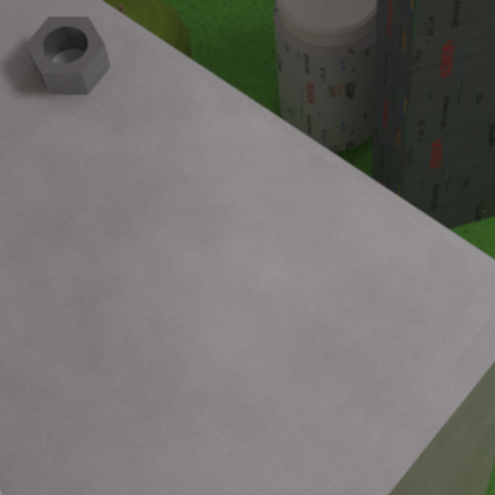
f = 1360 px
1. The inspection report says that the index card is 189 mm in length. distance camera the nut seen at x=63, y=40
approximately 512 mm
